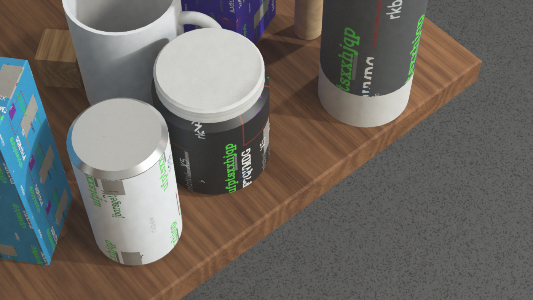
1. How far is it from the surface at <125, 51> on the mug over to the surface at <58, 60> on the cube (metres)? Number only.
0.096
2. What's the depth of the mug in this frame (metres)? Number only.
0.68
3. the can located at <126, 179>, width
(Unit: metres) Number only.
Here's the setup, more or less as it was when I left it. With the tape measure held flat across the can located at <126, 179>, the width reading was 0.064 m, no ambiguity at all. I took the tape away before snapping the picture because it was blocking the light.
0.064
